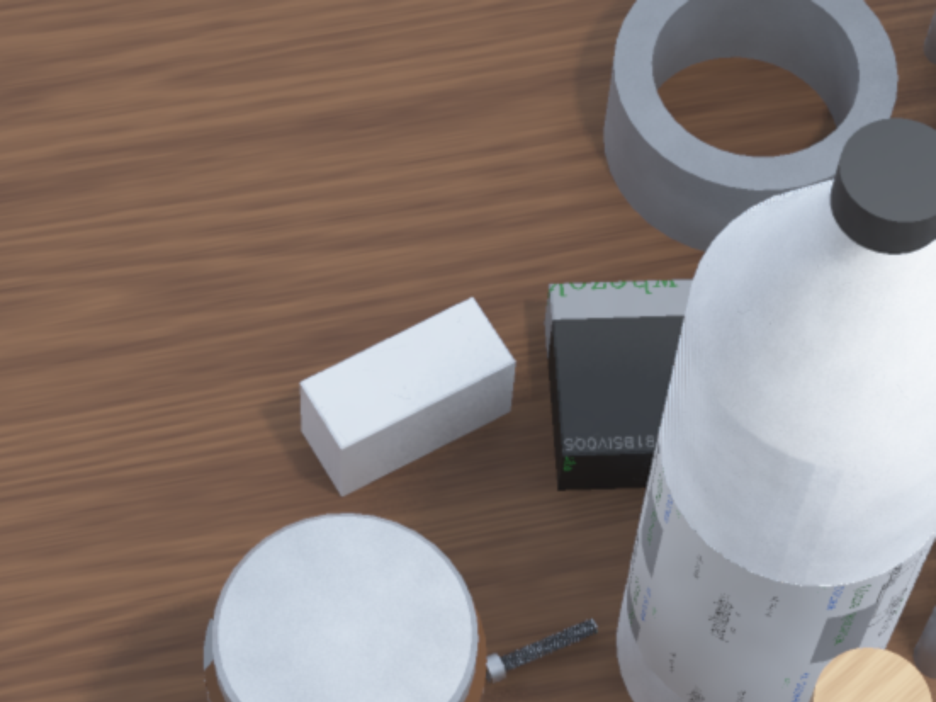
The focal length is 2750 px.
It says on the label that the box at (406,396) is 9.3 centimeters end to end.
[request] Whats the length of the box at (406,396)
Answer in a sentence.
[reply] Along its longest axis, the box at (406,396) measures 9.3 centimeters.
